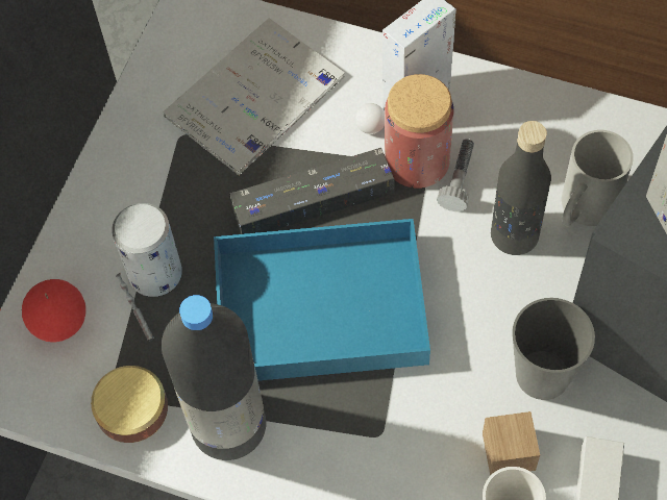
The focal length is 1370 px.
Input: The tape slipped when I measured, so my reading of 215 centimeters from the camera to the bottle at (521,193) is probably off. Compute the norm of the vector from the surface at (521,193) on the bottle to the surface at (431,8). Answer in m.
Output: Around 0.25 metres, point to point.
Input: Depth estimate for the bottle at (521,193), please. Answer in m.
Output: Close to 1.55 metres.
